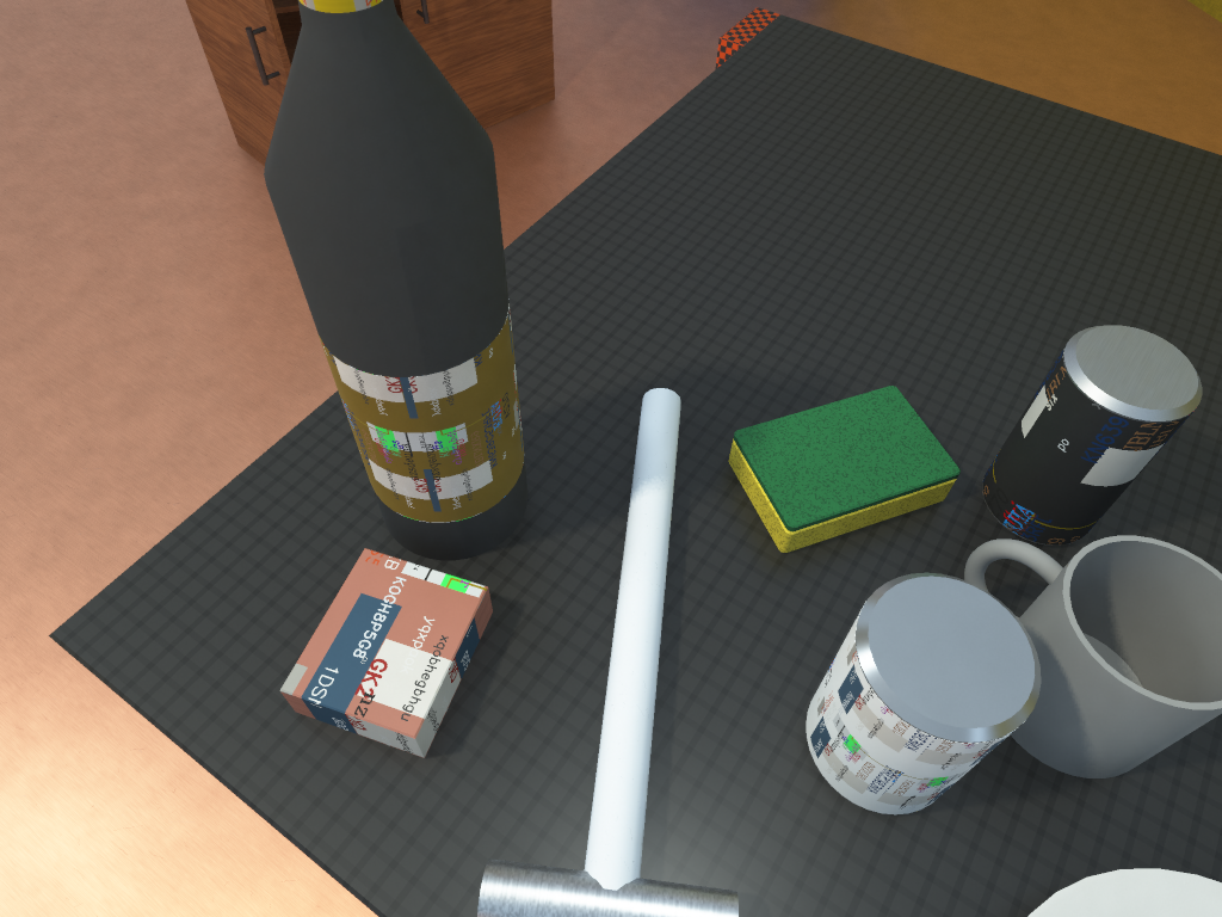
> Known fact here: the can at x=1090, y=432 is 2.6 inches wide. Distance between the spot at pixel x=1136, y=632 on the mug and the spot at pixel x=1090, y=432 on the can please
4.3 inches
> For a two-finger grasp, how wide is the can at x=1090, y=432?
2.6 inches
